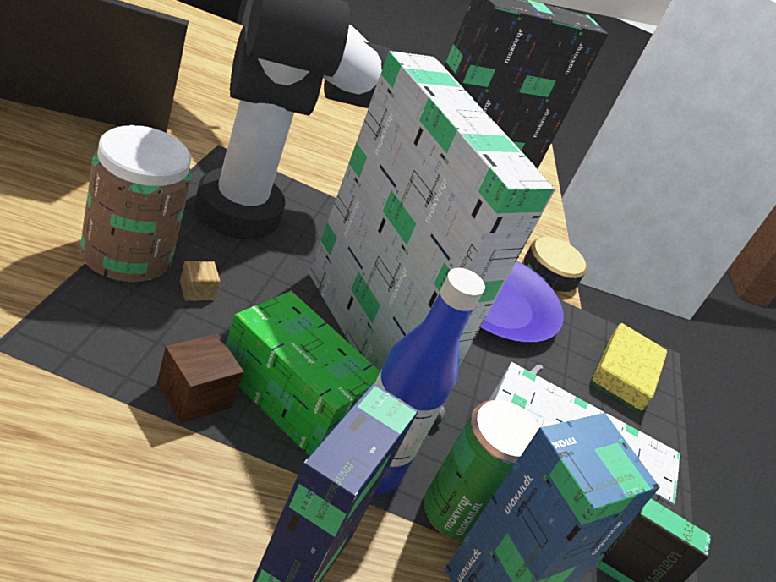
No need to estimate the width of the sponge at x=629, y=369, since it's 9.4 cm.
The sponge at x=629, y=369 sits 120.5 cm from the camera.
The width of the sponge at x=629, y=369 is 9.4 cm.
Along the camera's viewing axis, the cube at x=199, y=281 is 98.6 cm out.
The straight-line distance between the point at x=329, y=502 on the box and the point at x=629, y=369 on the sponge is 66.2 cm.
